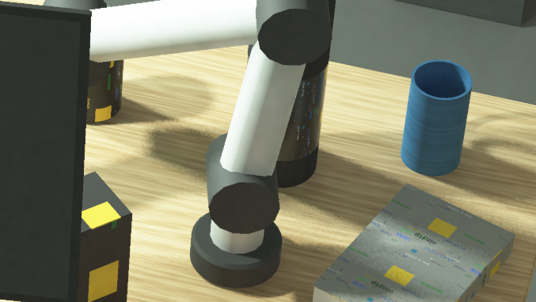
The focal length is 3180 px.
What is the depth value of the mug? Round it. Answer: 347 centimeters
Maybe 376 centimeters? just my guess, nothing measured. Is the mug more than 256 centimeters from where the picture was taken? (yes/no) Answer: Yes
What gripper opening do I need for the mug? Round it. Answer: 6 centimeters
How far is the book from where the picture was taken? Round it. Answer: 338 centimeters
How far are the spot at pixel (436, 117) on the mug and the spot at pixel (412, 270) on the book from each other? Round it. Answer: 19 centimeters
